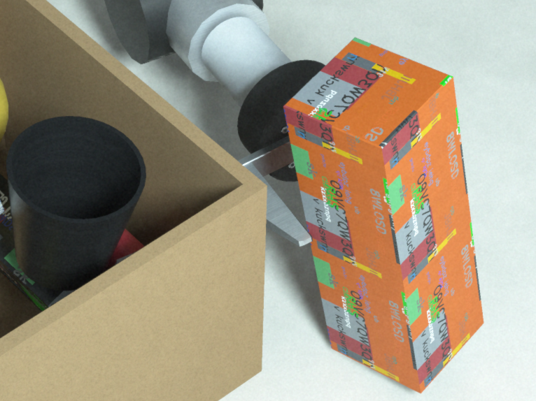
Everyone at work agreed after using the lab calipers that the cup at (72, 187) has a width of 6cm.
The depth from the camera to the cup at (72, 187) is 106cm.
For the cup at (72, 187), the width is 6cm.
